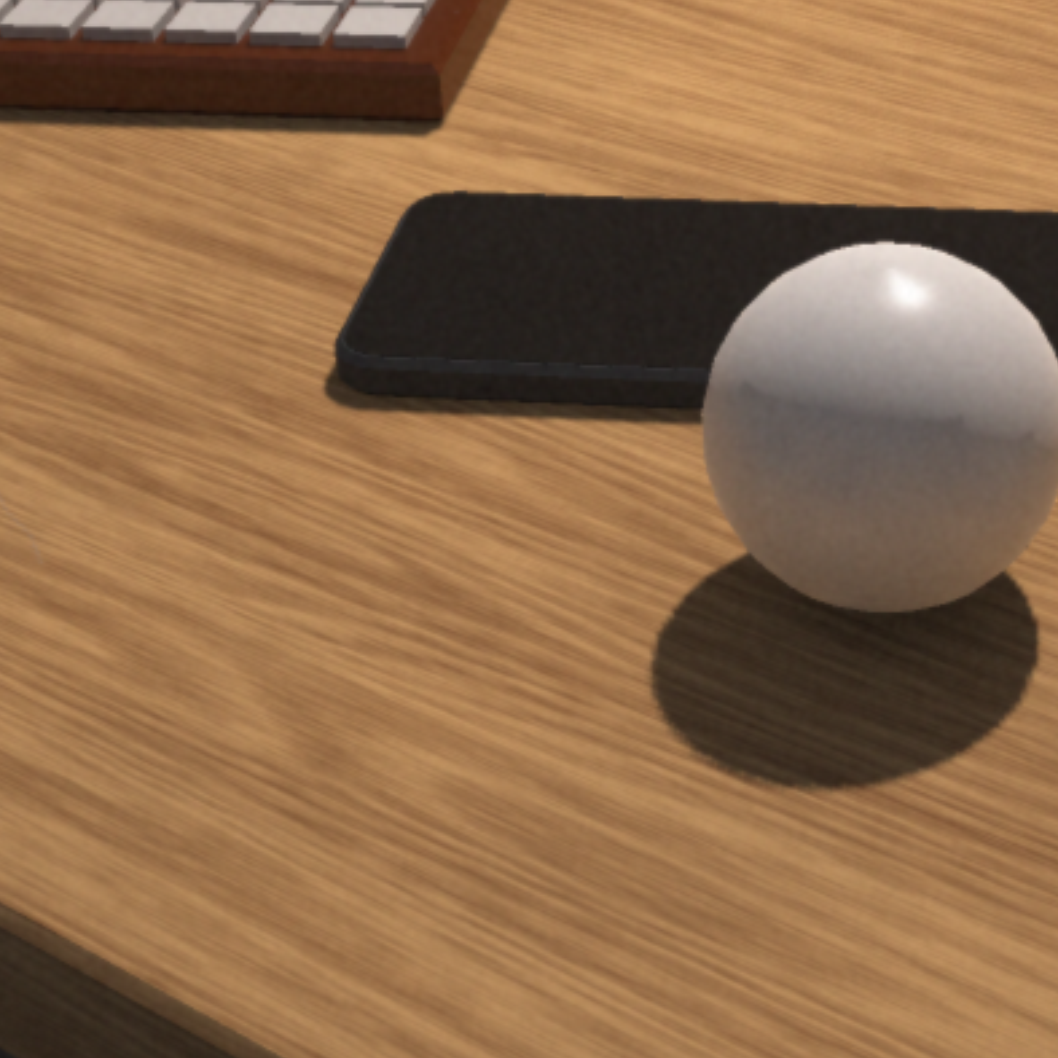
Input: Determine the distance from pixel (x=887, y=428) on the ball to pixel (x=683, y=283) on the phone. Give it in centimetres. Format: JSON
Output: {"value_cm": 12.2}
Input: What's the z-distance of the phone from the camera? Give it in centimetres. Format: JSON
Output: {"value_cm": 48.8}
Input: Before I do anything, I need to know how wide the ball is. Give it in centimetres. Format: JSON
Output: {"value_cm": 5.5}
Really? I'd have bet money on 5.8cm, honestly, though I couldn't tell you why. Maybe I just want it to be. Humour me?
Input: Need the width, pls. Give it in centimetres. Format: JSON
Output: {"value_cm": 5.5}
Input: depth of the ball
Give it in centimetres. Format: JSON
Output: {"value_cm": 37.5}
